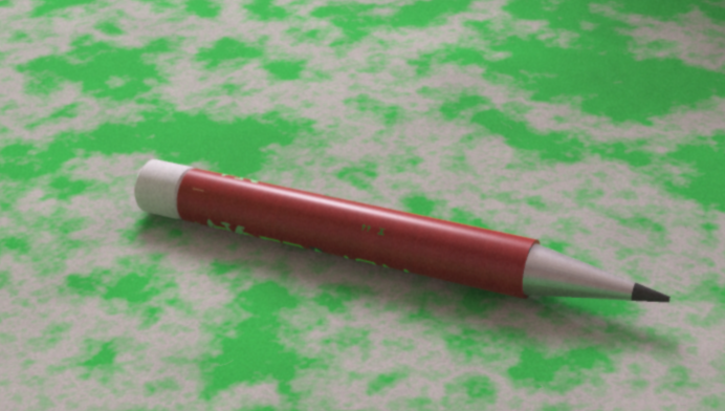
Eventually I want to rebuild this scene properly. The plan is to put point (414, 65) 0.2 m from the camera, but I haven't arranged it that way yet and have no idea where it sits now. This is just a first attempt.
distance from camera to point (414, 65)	0.38 m
